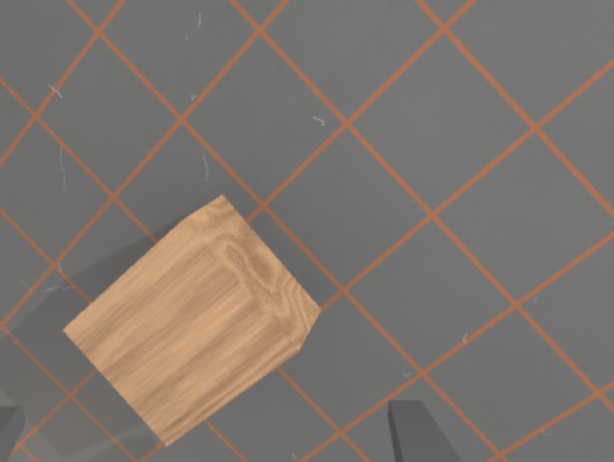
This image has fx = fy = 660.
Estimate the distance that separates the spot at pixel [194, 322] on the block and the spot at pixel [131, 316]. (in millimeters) 15
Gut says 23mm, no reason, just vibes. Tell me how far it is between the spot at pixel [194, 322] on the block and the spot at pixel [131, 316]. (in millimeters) 15
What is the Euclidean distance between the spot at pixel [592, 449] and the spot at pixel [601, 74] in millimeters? 84
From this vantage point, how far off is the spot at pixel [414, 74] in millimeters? 141
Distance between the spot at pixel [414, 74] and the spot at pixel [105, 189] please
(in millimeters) 80
